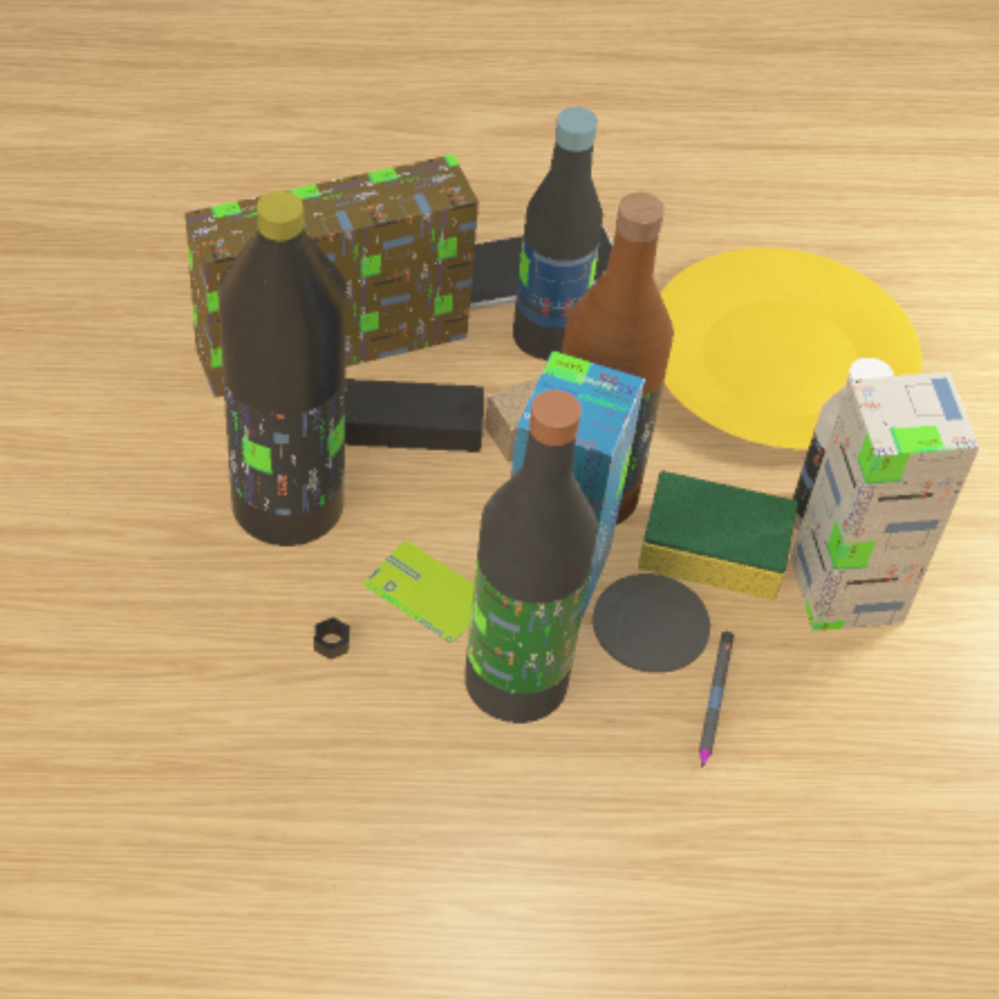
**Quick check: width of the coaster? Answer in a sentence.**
The physical width of the coaster comes out to 0.08 m.

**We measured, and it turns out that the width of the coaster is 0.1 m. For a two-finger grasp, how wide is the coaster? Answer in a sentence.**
In reality, the coaster is 0.1 m wide.

